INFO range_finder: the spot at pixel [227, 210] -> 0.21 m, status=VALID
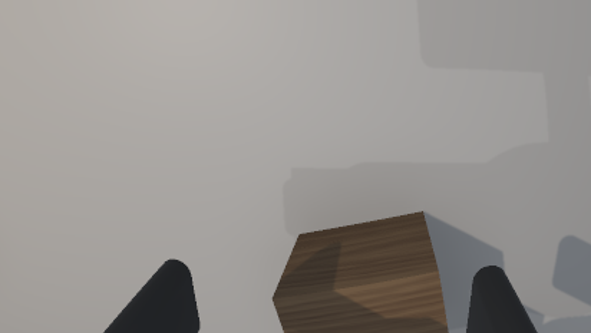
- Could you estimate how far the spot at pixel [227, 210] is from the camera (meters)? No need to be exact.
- 0.21 m
